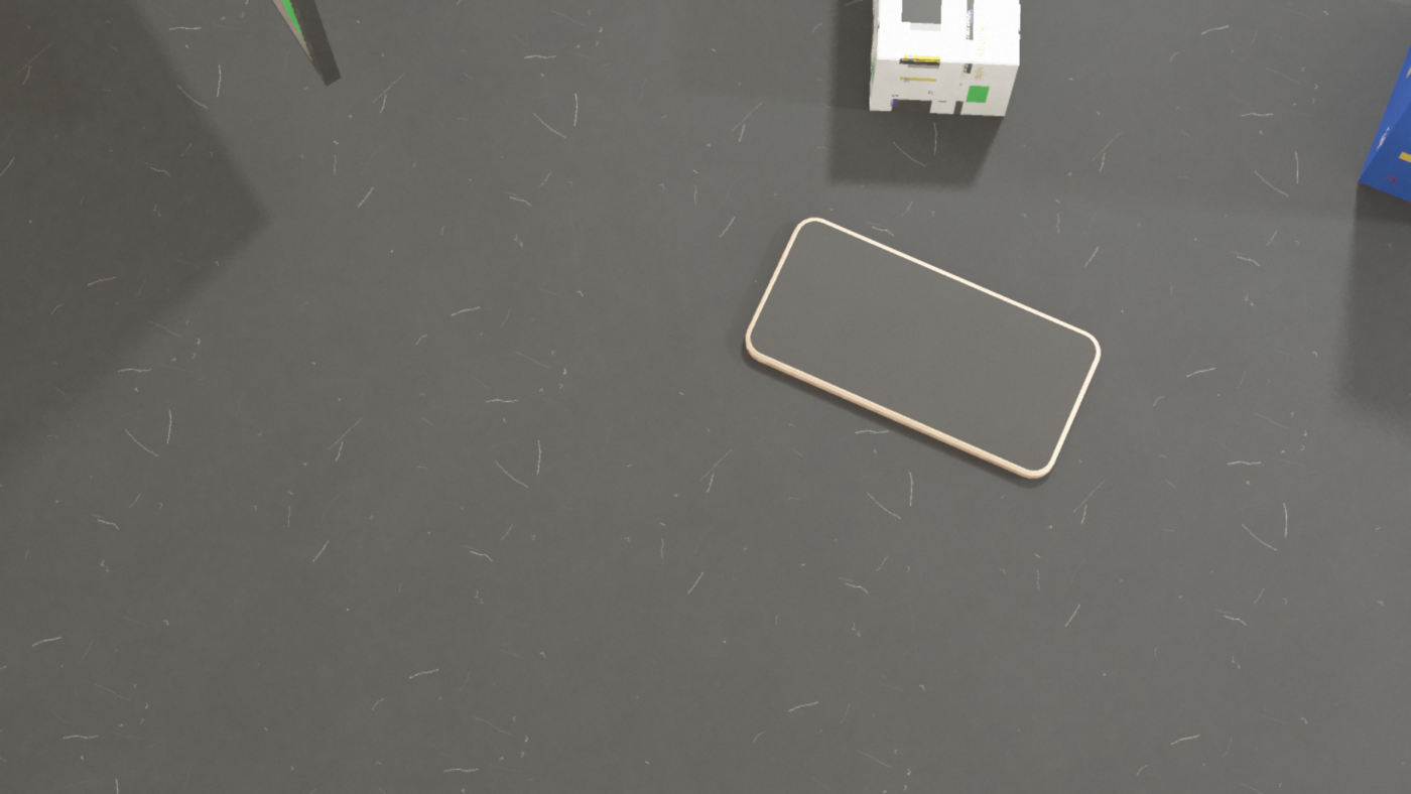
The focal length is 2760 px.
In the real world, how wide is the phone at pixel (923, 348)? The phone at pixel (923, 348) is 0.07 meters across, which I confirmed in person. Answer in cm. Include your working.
Actual span = 7.0 cm (as stated)
Answer: 7.0 cm
